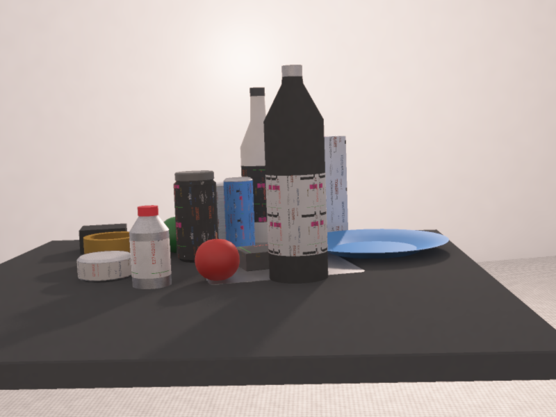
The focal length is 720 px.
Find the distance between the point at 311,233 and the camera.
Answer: Roughly 102.5 centimetres from the viewpoint.
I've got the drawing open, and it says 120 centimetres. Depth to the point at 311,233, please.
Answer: The answer is 120 centimetres.
